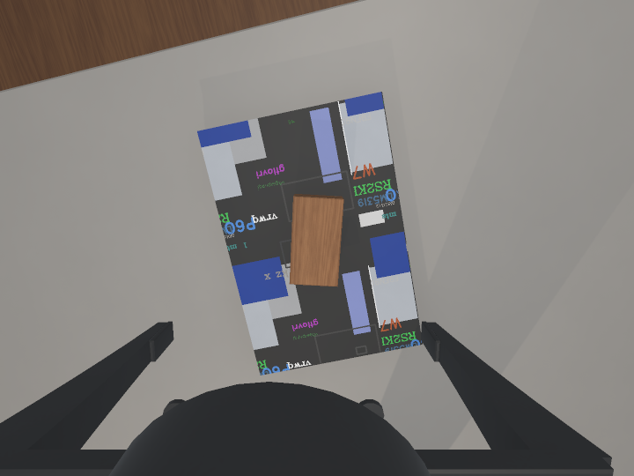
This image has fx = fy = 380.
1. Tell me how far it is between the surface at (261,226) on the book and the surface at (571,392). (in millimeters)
376
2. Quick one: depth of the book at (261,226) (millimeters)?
355
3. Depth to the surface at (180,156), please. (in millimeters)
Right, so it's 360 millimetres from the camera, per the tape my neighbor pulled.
360
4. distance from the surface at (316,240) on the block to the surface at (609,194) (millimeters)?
290
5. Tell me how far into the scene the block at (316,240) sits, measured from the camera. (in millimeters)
332
